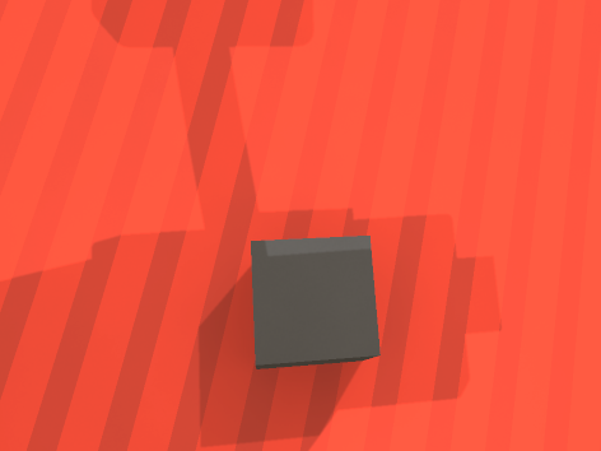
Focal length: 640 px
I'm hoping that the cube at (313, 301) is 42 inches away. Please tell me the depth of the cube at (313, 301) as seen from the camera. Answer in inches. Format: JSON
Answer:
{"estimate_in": 8}
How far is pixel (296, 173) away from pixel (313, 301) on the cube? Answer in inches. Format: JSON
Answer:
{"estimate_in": 3}
